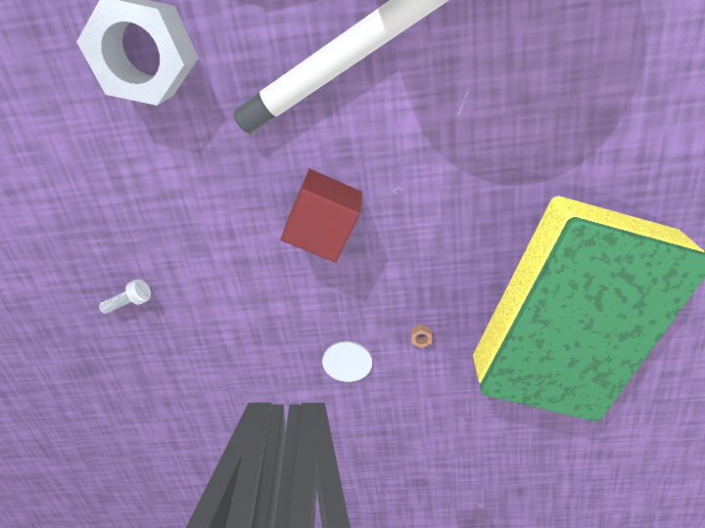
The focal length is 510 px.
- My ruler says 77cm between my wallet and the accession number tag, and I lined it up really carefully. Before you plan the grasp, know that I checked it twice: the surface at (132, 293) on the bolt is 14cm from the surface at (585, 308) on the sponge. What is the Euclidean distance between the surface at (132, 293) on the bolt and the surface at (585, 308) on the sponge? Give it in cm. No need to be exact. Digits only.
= 14
